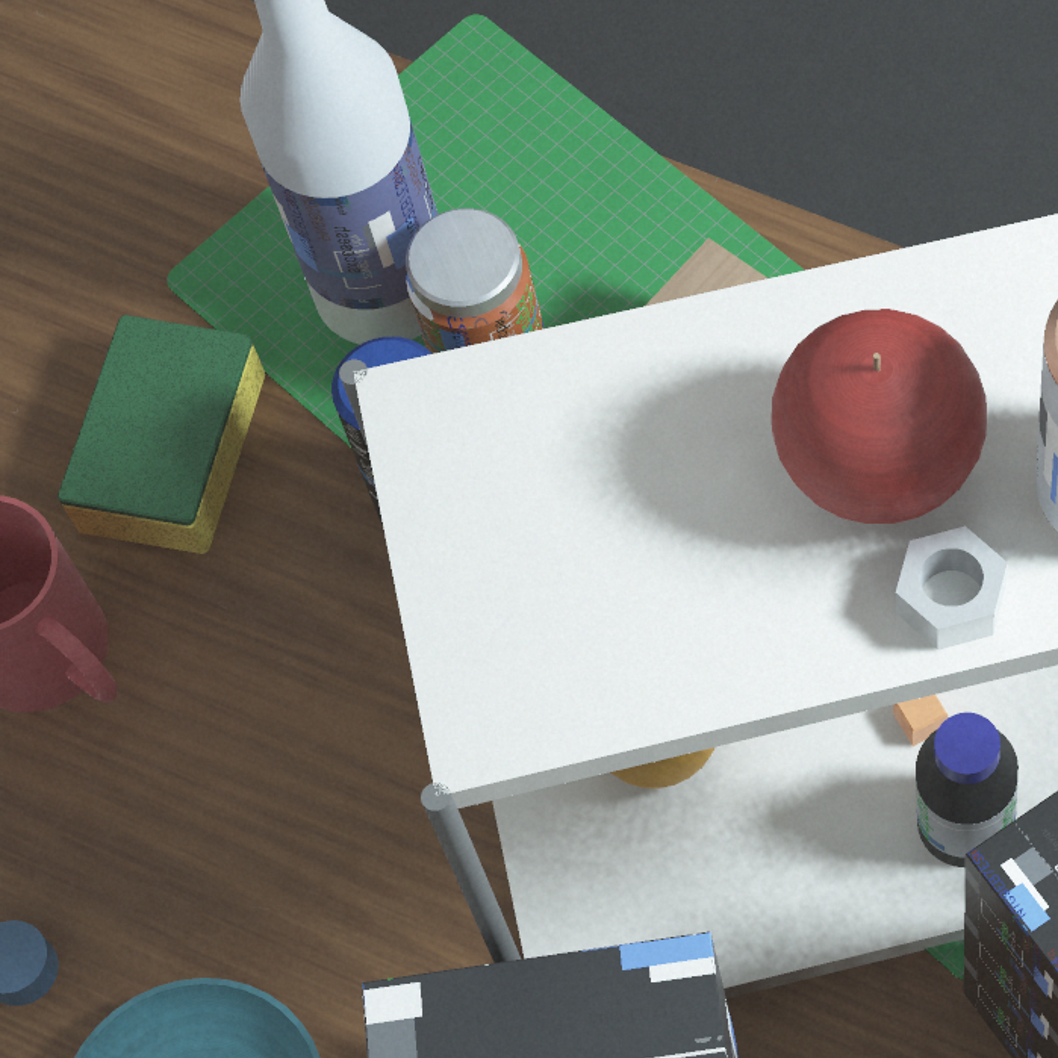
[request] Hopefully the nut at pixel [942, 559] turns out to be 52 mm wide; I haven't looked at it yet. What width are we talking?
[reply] Approx. 40 mm
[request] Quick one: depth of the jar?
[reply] Approx. 1486 mm
